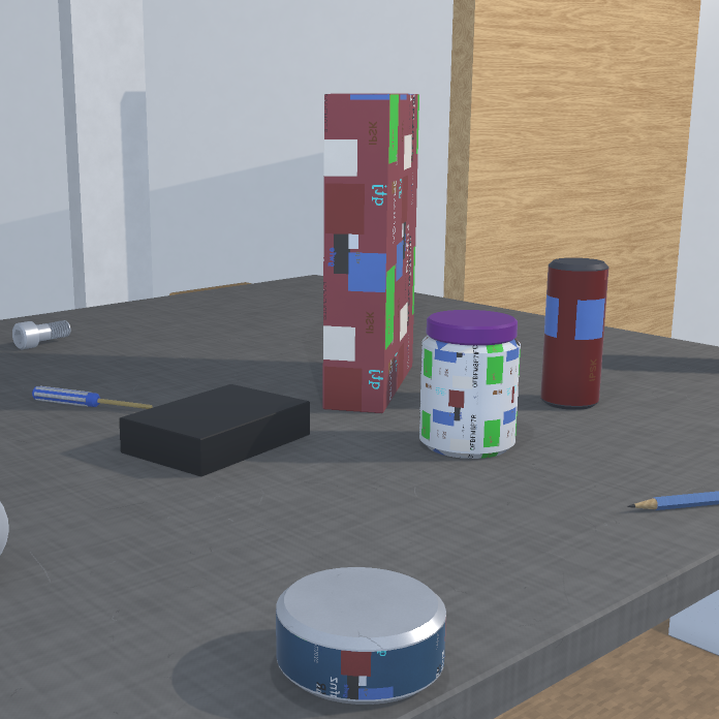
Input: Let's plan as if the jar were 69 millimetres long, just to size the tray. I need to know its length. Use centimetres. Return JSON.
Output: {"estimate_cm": 11.8}
